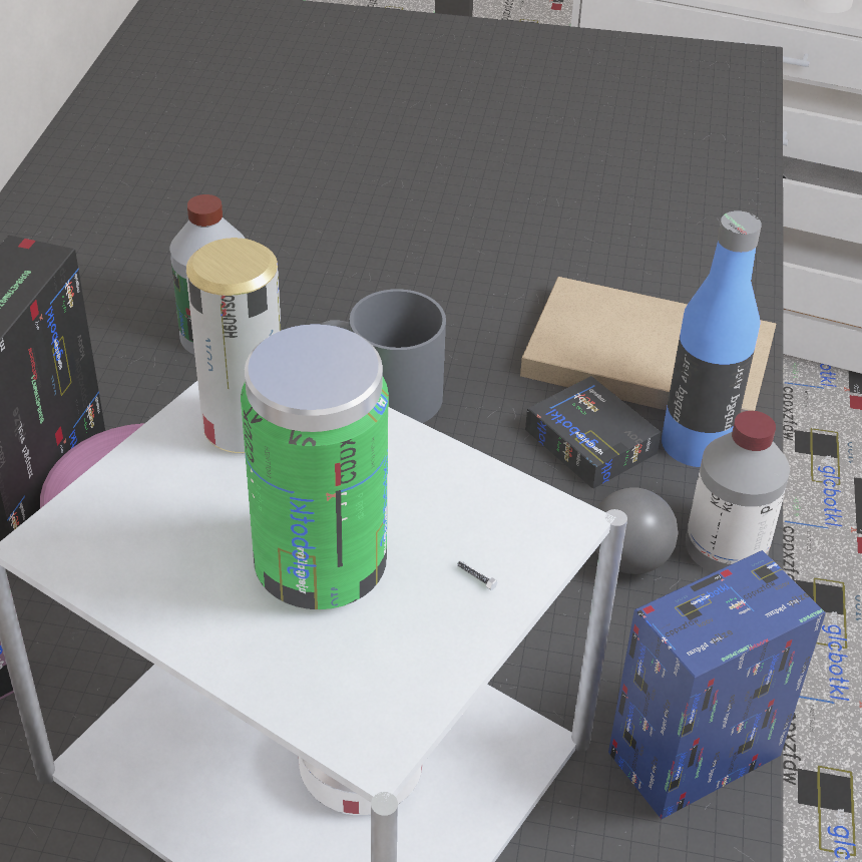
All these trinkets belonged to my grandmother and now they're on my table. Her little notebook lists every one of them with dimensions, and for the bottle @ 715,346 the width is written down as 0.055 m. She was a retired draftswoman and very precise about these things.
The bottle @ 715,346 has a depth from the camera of 1.077 m.
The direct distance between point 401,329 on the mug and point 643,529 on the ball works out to 0.292 m.
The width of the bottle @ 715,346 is 0.055 m.
